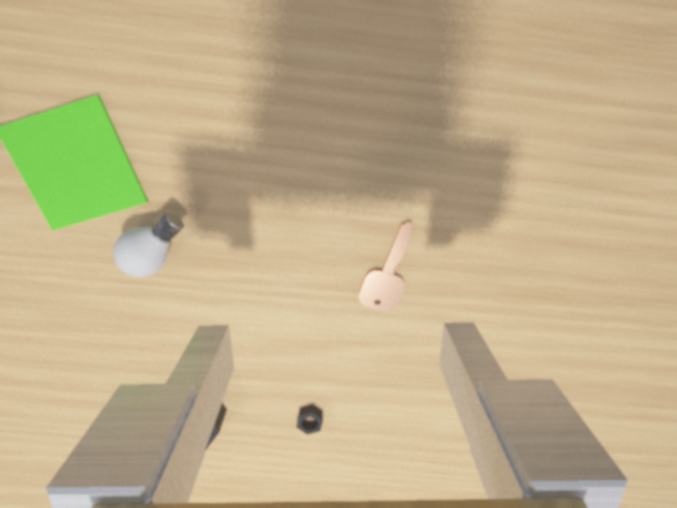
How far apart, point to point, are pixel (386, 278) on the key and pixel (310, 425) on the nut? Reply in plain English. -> Around 11.5 cm.
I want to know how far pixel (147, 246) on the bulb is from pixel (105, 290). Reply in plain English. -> roughly 5.6 cm
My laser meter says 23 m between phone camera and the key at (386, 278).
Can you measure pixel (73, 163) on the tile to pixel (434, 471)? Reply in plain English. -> Straight line: 29.7 cm.
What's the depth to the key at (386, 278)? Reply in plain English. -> I think there's been a mix-up: it looks like 23.3 cm, not 23 m.
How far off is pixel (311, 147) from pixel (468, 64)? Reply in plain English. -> I'd say 8.6 cm.
